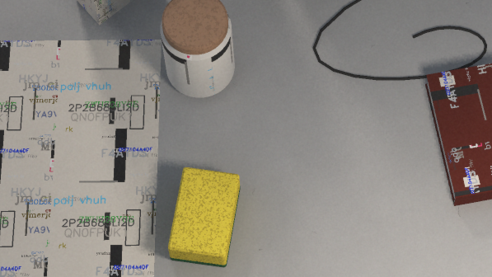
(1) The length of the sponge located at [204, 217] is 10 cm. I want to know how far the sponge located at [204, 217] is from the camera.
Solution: 201 cm.
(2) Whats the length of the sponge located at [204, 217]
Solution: That's given as 10 cm.
